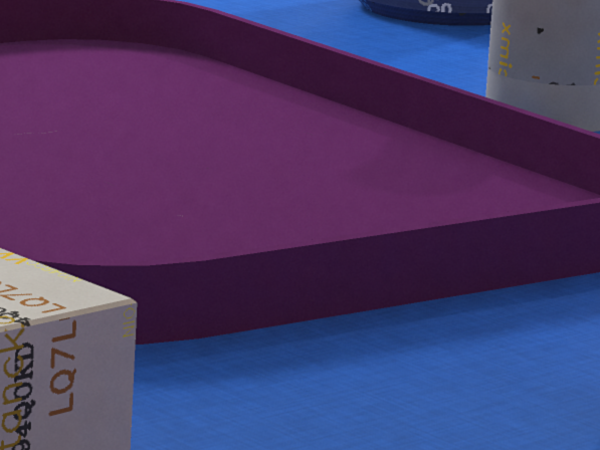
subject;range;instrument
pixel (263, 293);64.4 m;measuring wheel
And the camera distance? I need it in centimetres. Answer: Roughly 64.4 cm. The 64.4 m figure must have the wrong number or unit.
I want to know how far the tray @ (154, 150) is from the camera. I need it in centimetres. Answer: 79.3 cm
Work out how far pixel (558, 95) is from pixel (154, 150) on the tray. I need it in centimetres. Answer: 13.8 cm
